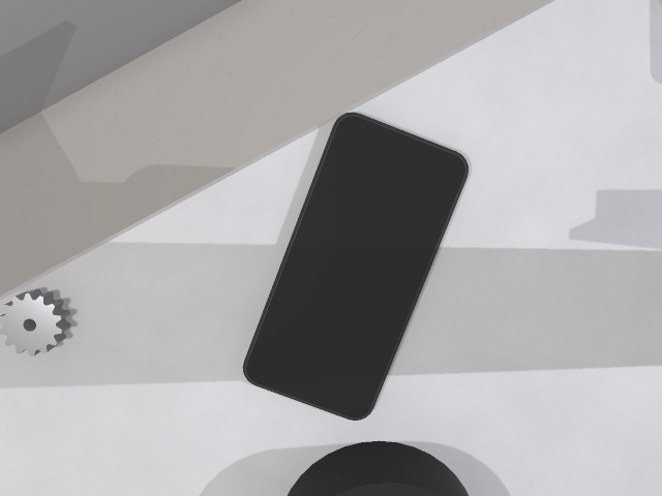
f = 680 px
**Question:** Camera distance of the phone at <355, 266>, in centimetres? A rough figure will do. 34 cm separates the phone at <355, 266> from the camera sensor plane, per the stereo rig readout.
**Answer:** 34

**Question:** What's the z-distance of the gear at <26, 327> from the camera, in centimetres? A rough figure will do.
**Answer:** 34

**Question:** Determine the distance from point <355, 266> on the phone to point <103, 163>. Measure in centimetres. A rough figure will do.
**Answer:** 100

